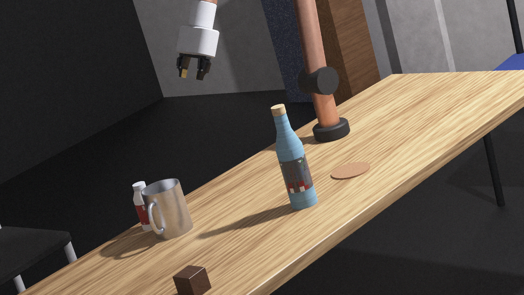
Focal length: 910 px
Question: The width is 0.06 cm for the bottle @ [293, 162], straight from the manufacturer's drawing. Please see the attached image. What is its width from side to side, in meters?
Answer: 0.06 cm can't be right. It looks like about 0.06 metres.

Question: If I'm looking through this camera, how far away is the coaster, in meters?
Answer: 2.13 metres.

